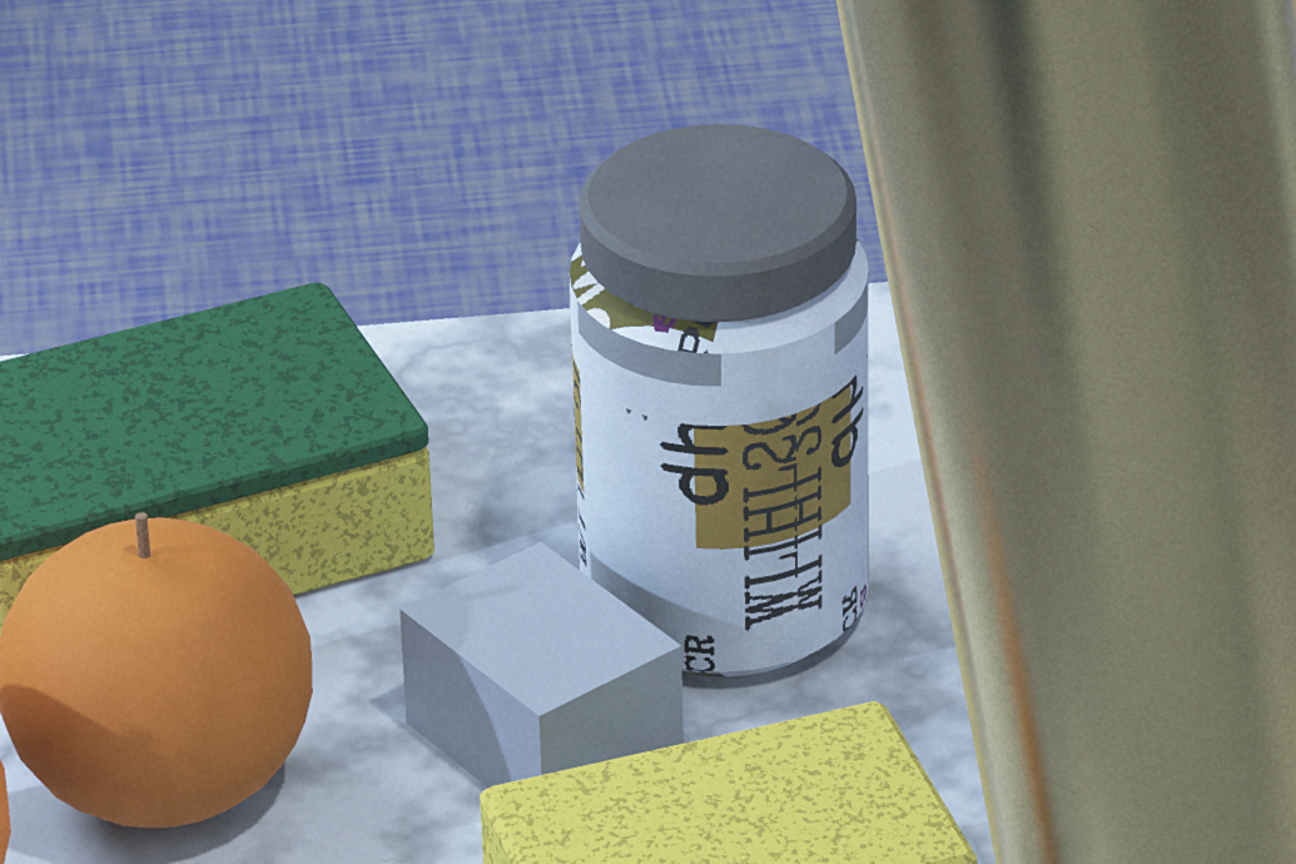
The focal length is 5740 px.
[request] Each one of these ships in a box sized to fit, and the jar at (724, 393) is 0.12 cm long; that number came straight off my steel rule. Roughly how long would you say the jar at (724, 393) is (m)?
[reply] 0.12 cm can't be right. It looks like about 0.12 meters.
